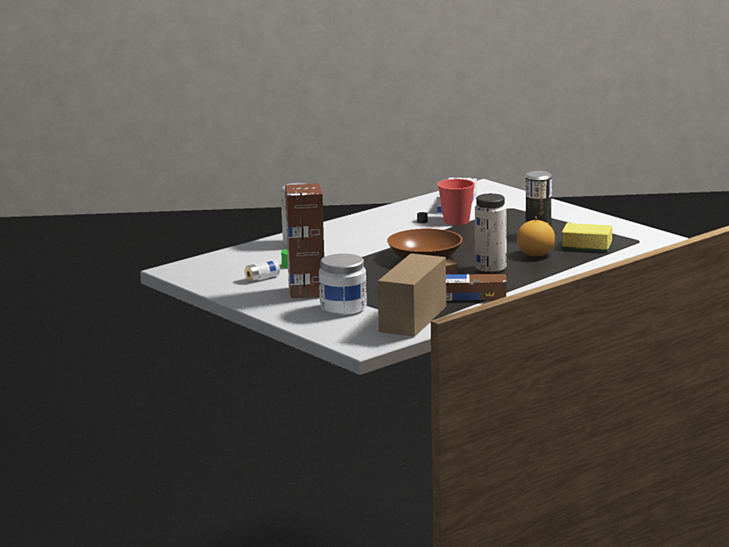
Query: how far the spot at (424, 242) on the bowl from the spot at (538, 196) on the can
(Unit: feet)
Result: 0.8
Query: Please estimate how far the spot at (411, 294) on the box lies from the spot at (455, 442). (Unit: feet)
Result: 1
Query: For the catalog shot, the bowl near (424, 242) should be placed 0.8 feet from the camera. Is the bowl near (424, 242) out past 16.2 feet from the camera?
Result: no
